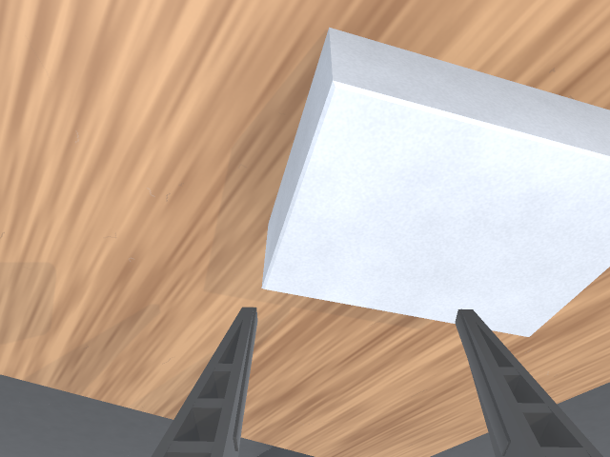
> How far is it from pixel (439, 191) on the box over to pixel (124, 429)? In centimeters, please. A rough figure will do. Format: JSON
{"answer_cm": 219}
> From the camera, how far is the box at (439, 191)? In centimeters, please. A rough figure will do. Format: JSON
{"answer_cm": 10}
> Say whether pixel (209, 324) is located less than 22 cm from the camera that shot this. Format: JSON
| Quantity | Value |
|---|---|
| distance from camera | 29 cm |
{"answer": false}
